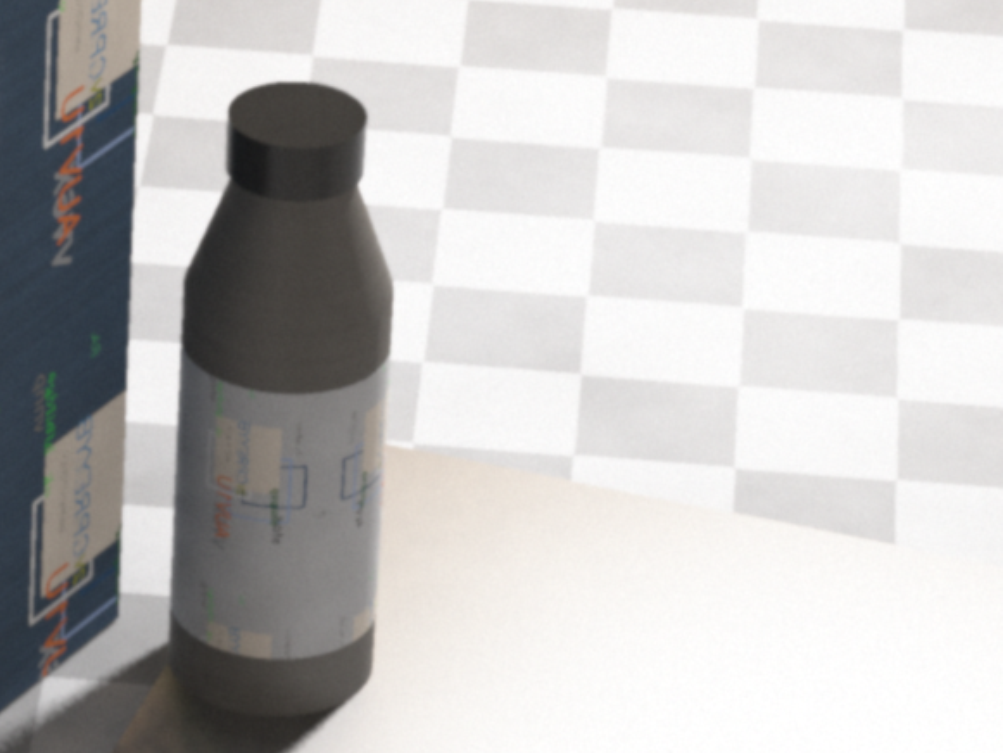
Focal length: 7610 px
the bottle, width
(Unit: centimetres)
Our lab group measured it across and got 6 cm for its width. 6
